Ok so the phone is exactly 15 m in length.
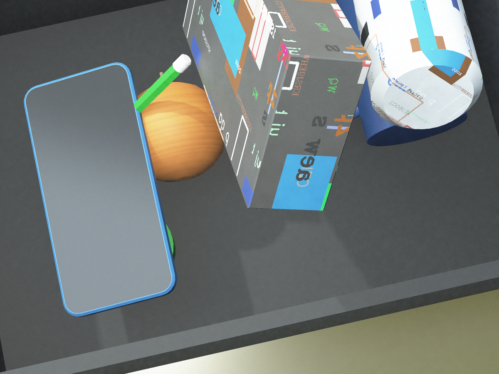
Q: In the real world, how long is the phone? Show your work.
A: 15 m can't be right, so I'll go by the picture.
Distance ≈ 69.4 cm
Edges: (73, 75), (123, 305)
Span in pixels = √((123 − 73)² + (305 − 75)²) = 235 px
Focal length ≈ 1100 px
True span = distance × span in pixels / focal length = 69.4 × 235 / 1100 = 14.8 cm
